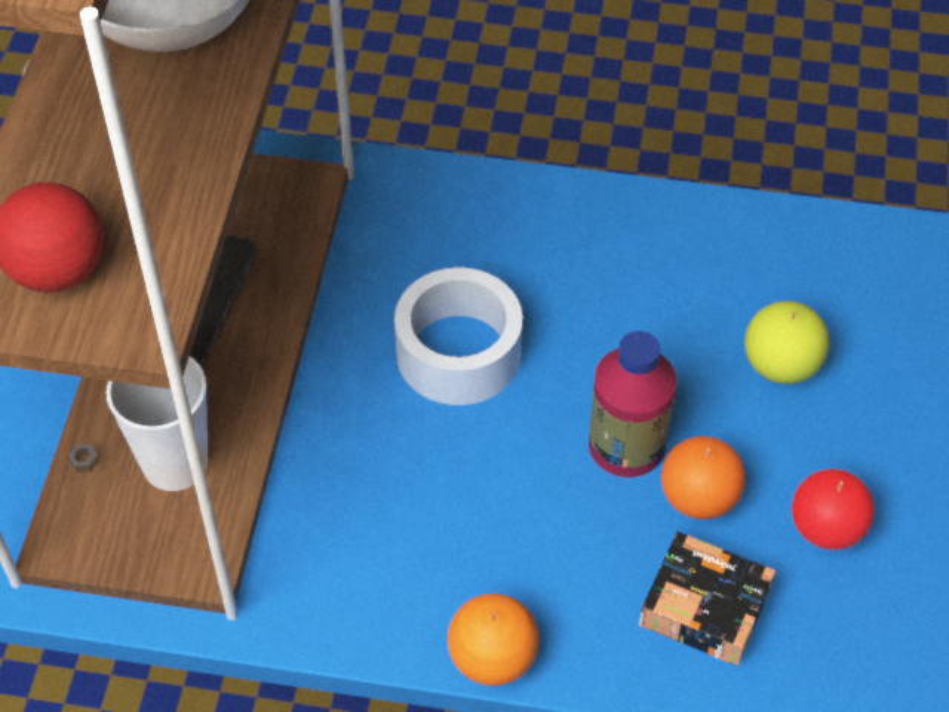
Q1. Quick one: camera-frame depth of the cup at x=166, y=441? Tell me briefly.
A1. About 1285mm from the camera.

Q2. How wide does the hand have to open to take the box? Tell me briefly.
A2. Just about 77mm.

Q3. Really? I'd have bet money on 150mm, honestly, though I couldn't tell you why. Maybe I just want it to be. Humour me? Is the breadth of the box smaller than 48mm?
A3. No

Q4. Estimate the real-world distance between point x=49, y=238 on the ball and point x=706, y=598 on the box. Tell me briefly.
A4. About 539mm apart.

